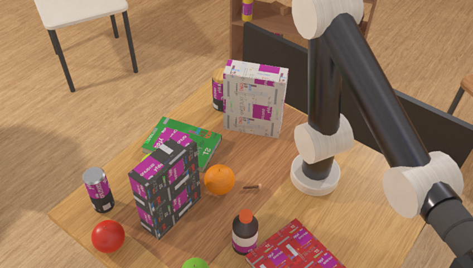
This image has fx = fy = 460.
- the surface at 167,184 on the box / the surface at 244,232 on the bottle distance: 0.204 m
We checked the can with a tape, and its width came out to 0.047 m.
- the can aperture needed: 0.047 m
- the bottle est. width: 0.052 m
